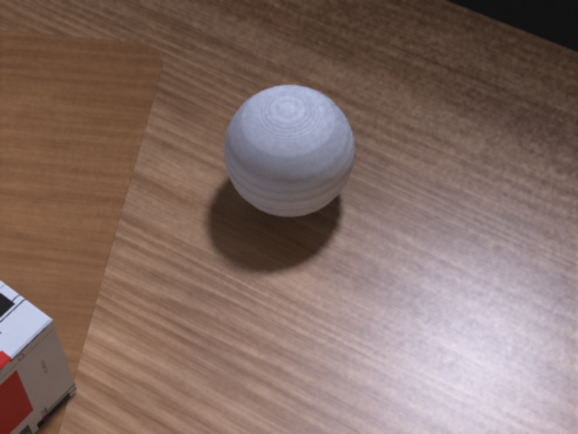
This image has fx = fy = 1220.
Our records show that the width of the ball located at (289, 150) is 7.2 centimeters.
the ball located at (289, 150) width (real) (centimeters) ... 7.2
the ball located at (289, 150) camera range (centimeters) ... 65.3
